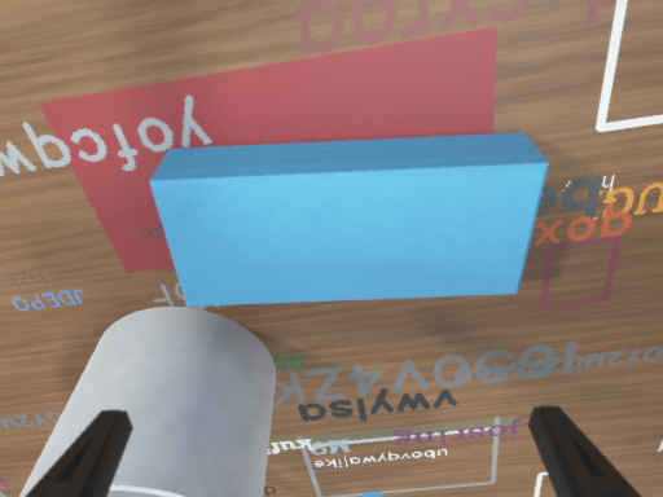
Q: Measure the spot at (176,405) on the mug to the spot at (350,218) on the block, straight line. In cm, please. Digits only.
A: 8.8
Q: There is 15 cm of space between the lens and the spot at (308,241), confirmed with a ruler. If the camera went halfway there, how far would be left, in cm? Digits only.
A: 7.5
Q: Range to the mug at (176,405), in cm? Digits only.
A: 16.3
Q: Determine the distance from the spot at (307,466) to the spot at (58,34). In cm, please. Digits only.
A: 23.4
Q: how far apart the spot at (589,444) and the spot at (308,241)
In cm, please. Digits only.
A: 8.9
